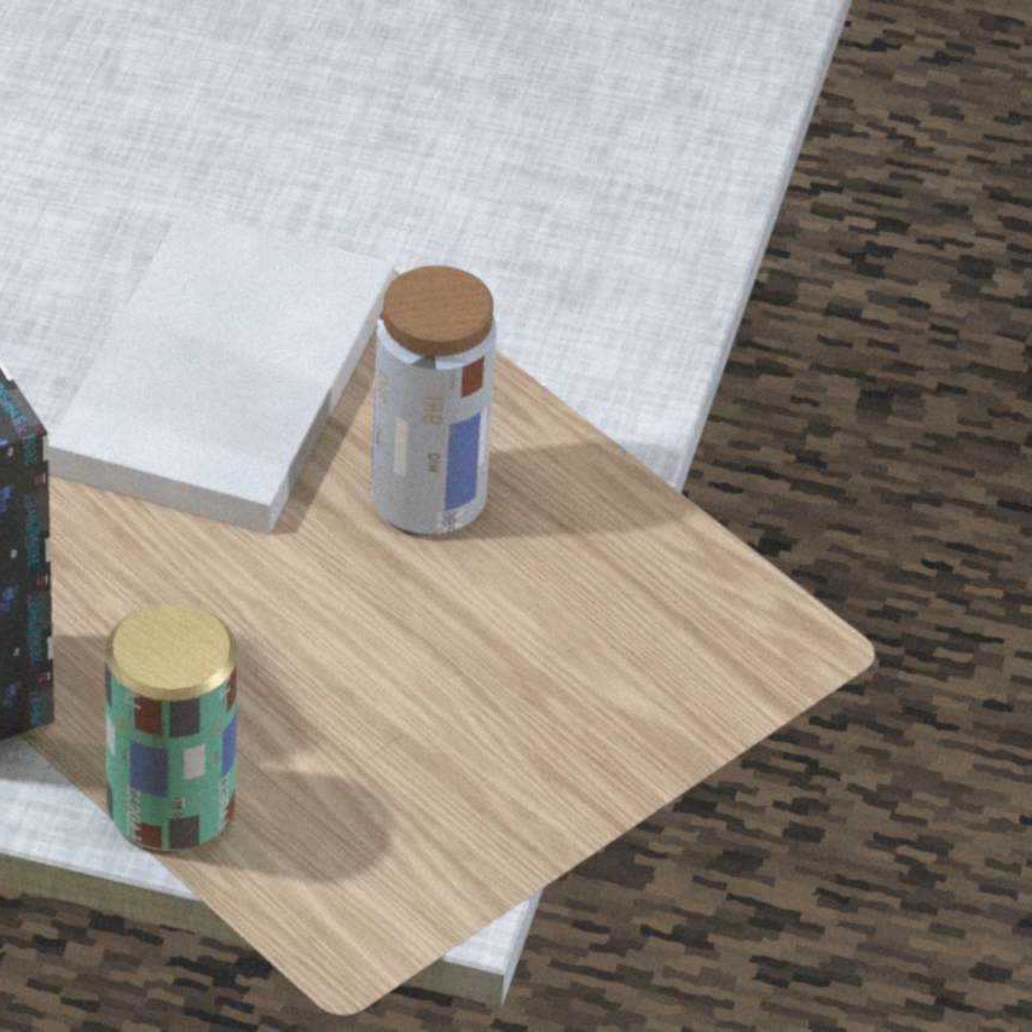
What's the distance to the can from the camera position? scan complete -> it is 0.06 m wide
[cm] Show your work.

Real size = 6.0 cm (from the question)
Opposite edges: (106, 726), (236, 726)
Apparent size = 236 − 106 = 130 px
Focal length ≈ 5120 px
Depth = focal length × real size ÷ apparent size = 5120 × 6.0 ÷ 130 = 236.3 cm
